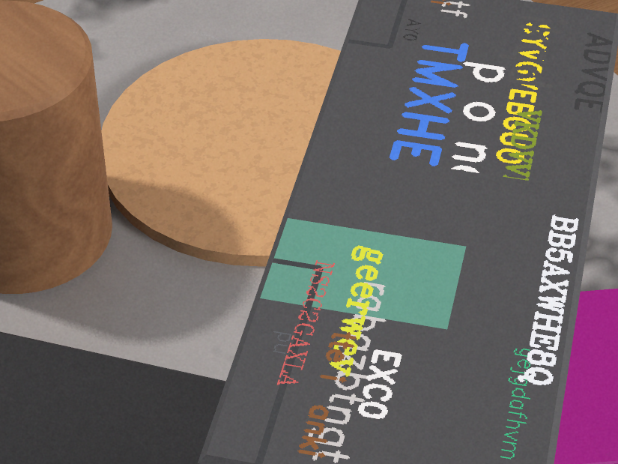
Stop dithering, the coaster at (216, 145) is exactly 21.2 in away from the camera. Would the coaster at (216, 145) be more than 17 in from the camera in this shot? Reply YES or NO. YES.
